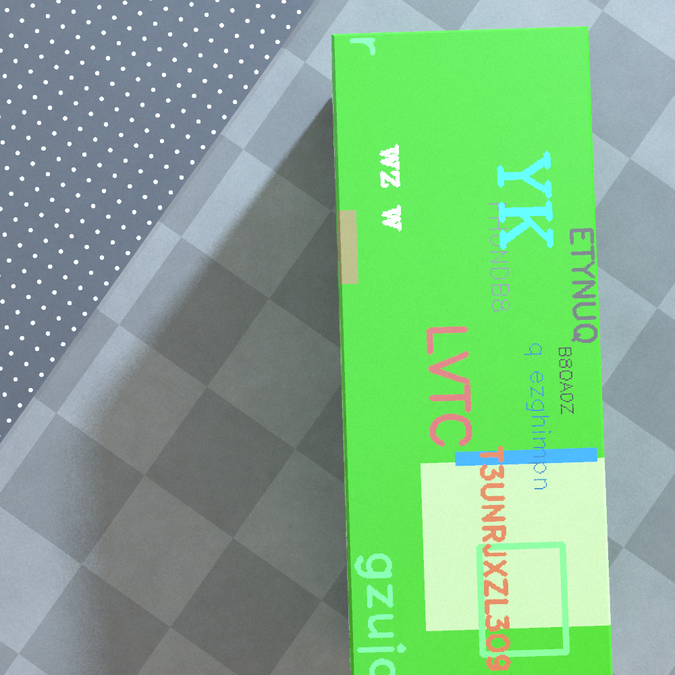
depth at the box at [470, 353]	0.31m
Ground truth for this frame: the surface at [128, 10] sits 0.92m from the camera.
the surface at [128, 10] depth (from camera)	0.92m
